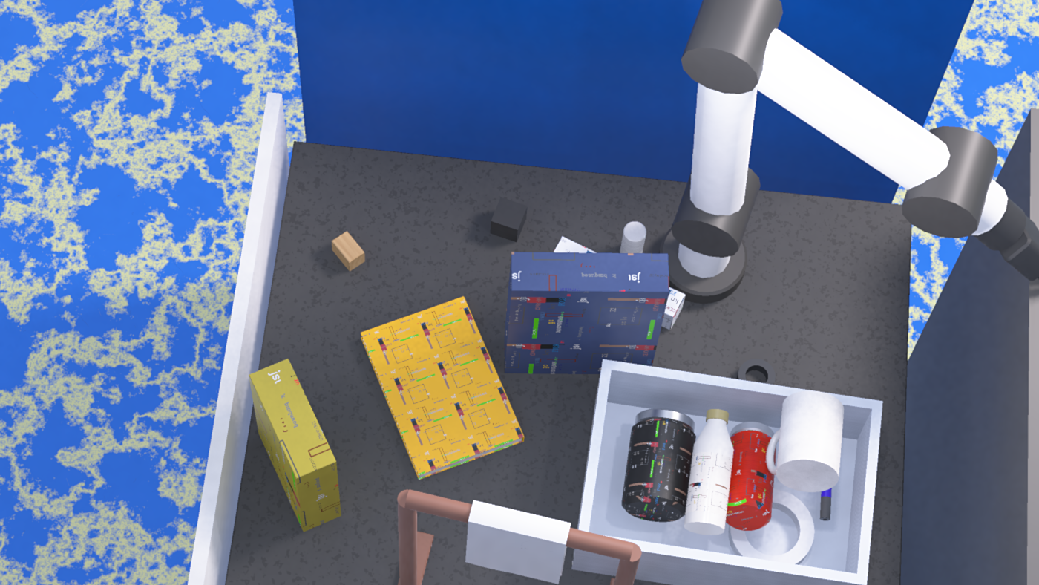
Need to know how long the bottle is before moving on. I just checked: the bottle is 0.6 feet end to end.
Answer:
0.6 feet
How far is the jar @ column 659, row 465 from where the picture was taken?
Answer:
roughly 11.1 feet
